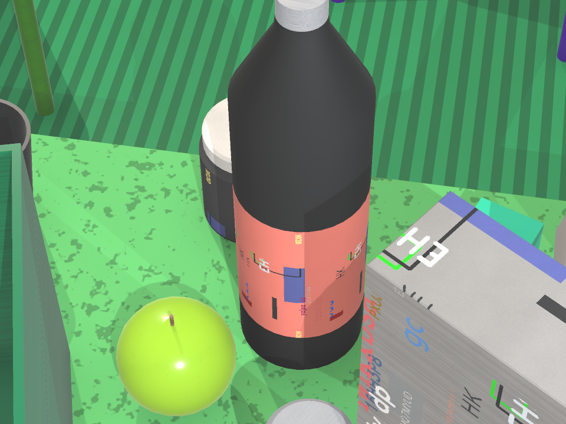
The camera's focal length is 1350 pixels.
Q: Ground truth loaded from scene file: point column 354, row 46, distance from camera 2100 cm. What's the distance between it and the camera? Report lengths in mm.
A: 2100 cm can't be right. It looks like about 2129 millimeters.
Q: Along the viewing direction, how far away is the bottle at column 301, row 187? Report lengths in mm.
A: 798 millimeters
